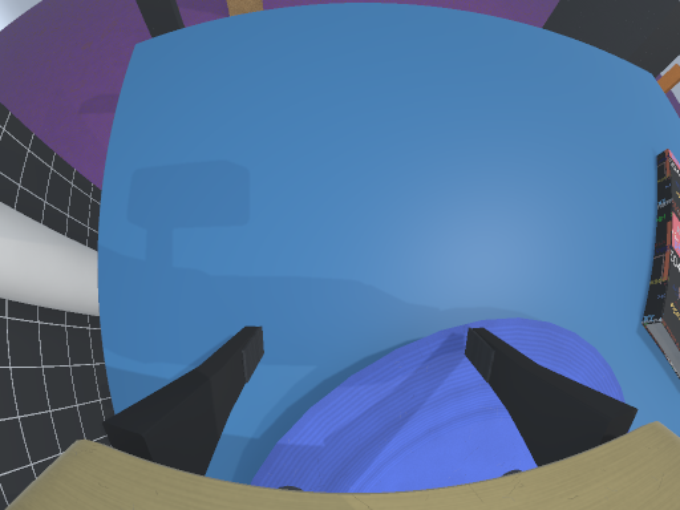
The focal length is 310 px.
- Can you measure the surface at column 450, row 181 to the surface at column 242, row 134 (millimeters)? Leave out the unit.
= 125
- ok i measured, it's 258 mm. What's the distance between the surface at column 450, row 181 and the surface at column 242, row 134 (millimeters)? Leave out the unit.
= 258
